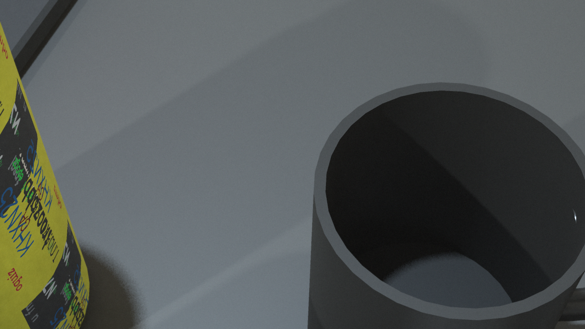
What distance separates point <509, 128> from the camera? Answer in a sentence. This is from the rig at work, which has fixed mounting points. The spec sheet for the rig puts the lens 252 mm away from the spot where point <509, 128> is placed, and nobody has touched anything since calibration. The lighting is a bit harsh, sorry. It's 252 mm away.
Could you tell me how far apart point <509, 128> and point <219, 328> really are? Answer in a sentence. It comes to 115 mm.
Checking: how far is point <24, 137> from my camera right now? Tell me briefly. Depth: 224 mm.
